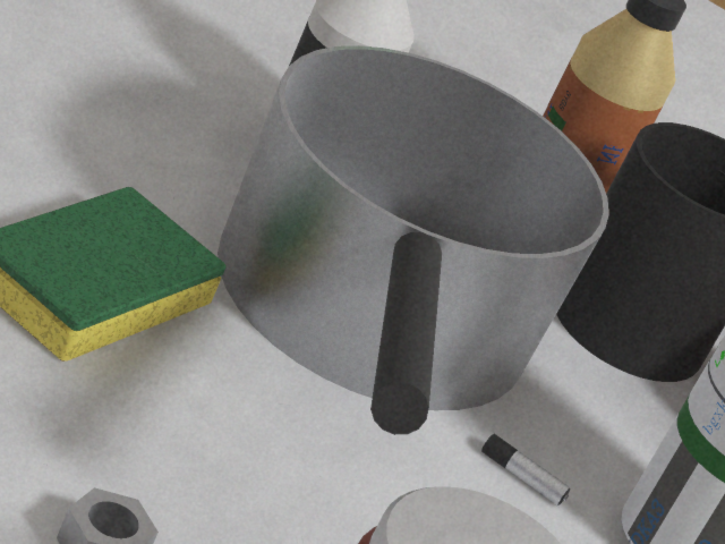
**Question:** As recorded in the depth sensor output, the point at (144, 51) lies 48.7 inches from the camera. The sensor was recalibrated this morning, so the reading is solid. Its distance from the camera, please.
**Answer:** It's 48.7 inches, as stated.

